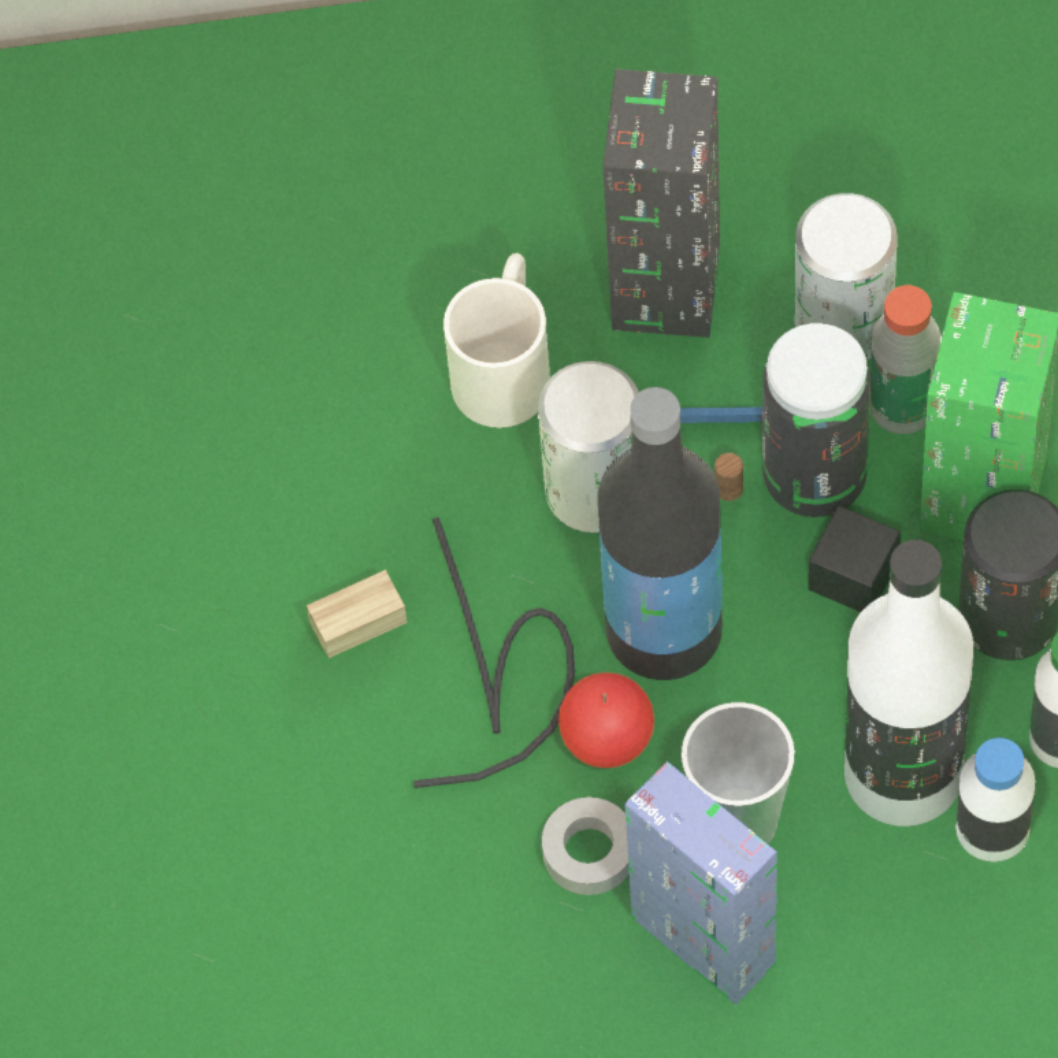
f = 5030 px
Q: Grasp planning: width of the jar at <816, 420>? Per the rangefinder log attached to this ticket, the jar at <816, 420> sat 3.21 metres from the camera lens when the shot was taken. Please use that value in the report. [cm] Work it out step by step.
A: Depth = 321.0 cm (as stated)
Endpoints: (763, 420), (868, 420)
Span in the image = 868 - 763 = 105 px
Physical span = depth × span in the image / focal length = 321.0 × 105 / 5030 = 6.7 cm
